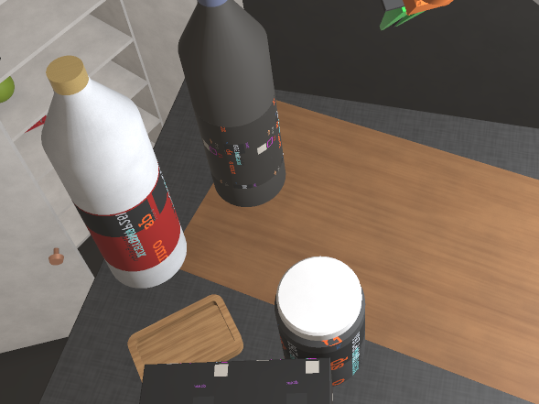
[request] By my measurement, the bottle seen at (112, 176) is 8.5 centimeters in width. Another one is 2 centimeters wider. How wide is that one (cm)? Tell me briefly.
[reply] Going by the figure you gave, it's 10.5 centimeters.
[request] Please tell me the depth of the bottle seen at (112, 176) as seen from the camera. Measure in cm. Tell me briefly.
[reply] The camera is 67 centimeters from the bottle seen at (112, 176).
